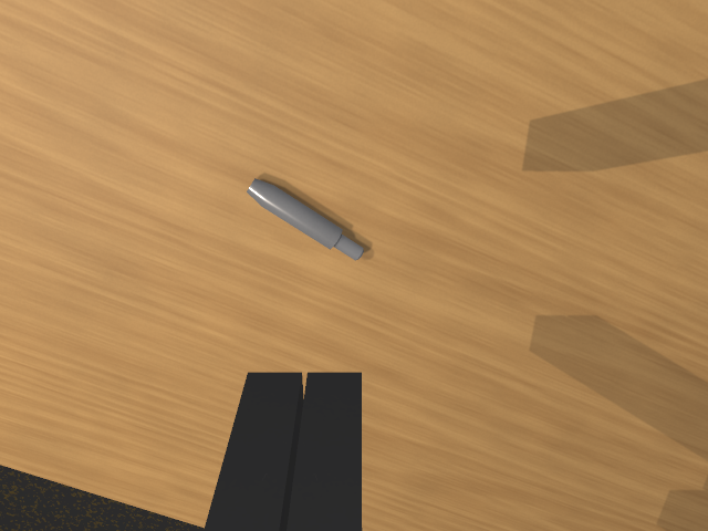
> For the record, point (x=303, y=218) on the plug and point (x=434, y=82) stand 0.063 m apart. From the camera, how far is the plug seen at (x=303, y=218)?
0.195 m
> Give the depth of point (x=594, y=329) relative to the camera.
0.221 m
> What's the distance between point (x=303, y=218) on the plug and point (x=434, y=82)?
0.063 m
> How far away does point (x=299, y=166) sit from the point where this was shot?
0.195 m
